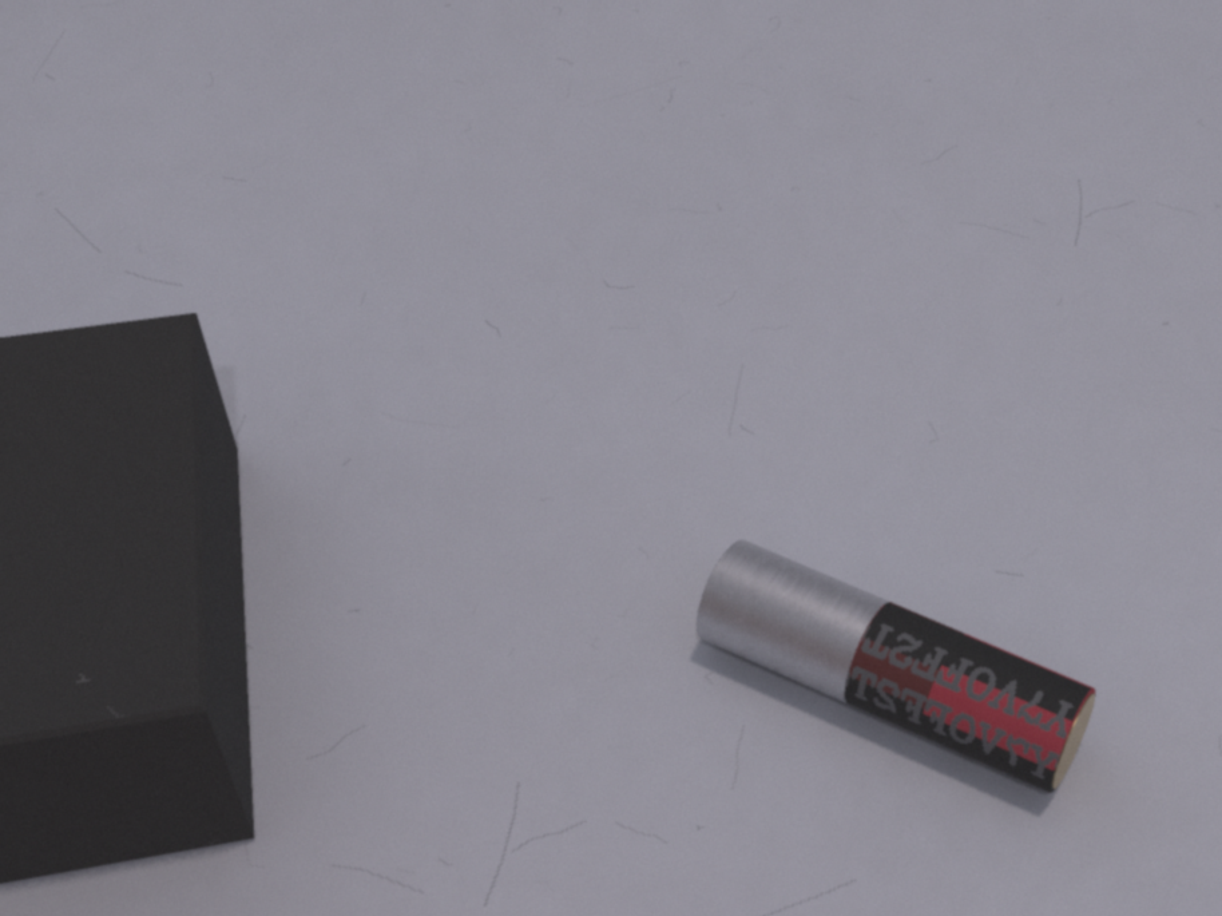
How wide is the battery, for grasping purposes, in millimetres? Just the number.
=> 18
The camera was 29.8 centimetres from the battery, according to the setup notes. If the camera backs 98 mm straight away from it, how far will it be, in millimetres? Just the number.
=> 396
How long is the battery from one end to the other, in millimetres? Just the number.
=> 66
